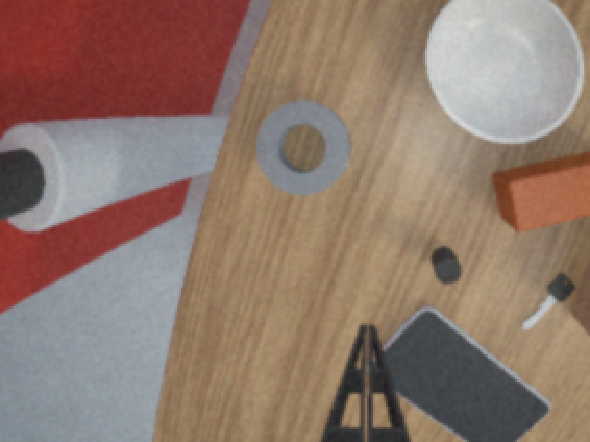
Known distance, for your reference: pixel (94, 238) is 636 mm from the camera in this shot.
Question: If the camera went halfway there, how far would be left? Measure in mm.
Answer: 318 mm.

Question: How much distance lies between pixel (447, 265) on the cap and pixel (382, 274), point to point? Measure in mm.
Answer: Around 46 mm.

